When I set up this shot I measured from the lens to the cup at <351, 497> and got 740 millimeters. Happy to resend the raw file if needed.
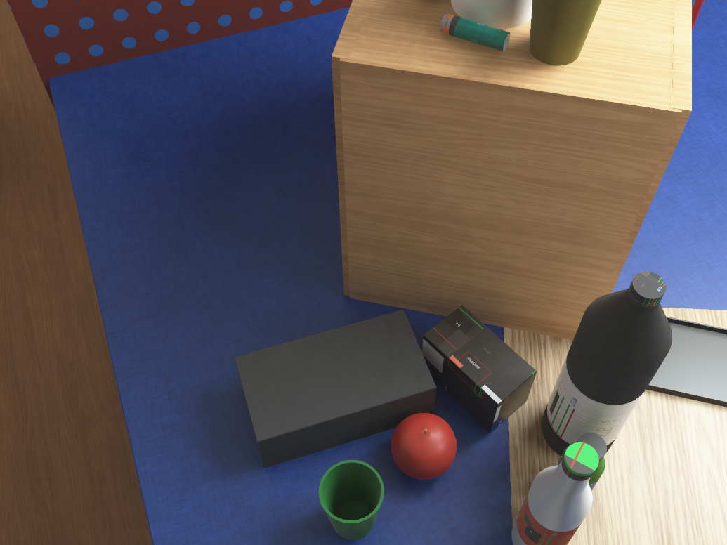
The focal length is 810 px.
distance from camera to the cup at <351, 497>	740 millimeters
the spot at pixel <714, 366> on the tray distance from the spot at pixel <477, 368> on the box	261 millimeters
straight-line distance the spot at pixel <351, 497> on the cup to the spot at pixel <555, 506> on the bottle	205 millimeters
